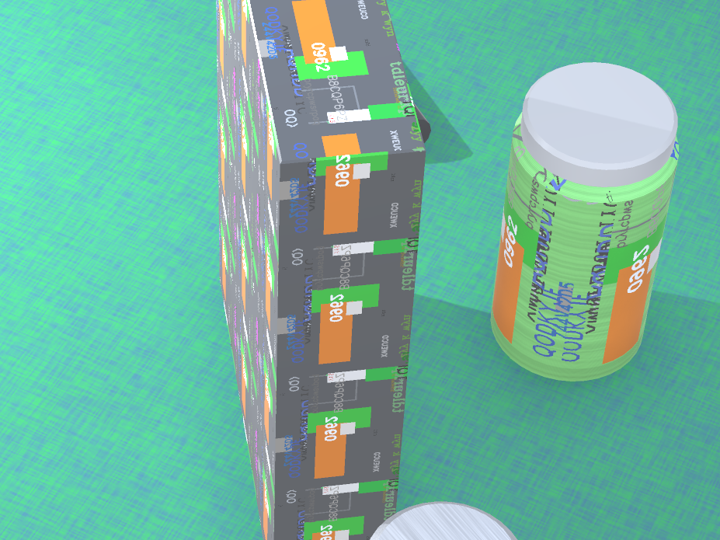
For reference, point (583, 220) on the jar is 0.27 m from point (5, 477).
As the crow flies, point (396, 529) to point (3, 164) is 0.361 m.
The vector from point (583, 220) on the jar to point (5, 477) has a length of 0.27 m.
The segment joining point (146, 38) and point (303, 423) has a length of 0.369 m.
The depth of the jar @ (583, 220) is 0.93 m.
